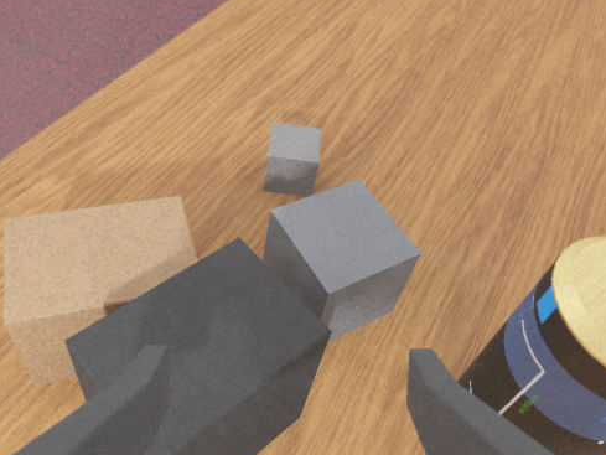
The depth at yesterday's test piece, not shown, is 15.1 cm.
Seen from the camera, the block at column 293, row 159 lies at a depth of 33.3 cm.
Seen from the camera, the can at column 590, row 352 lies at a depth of 15.8 cm.
